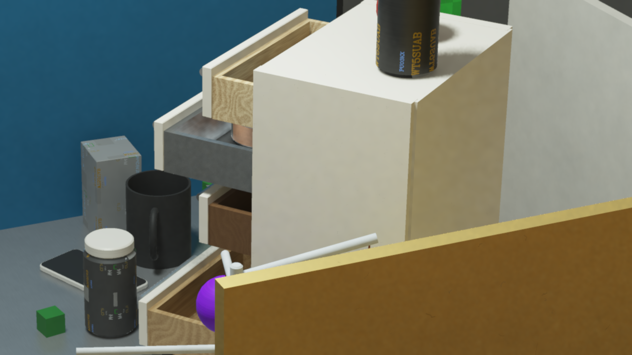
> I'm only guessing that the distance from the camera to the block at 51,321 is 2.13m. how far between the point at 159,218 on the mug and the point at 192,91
0.26m
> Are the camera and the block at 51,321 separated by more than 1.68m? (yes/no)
yes
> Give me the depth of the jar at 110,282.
2.42m
